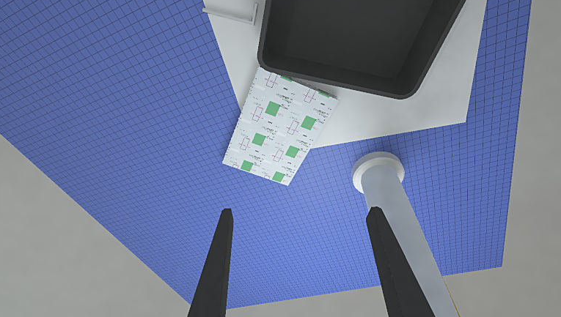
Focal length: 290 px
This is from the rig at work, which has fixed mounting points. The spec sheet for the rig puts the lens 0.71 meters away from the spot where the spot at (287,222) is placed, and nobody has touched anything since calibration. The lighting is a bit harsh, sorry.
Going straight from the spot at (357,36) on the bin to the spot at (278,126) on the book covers 0.195 meters.
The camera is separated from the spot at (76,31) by 0.457 meters.
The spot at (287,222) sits 0.71 meters from the camera.
